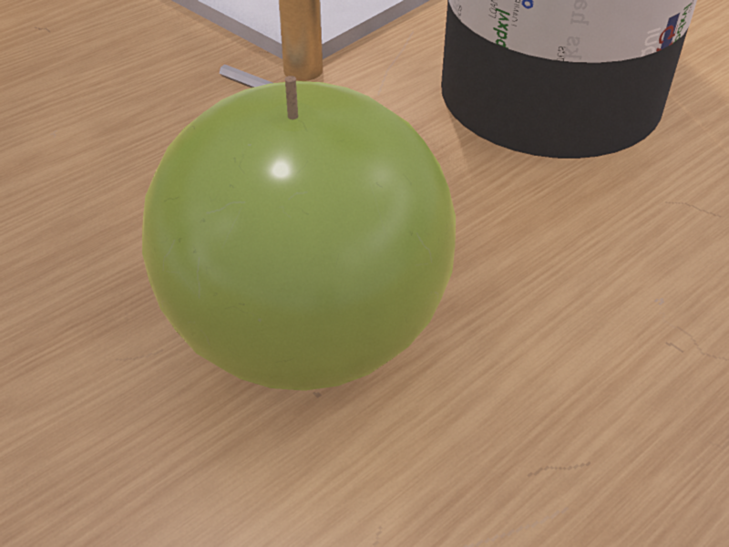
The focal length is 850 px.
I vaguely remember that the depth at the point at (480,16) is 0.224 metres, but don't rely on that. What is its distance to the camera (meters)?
The depth is 0.291 metres.
